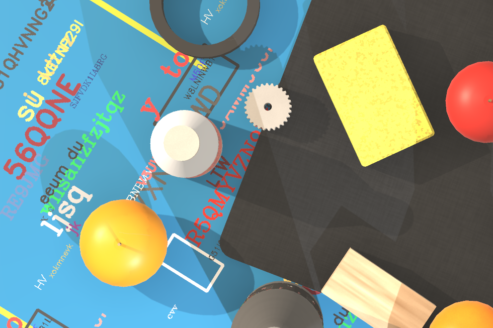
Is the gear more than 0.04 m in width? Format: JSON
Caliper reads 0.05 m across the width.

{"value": true}

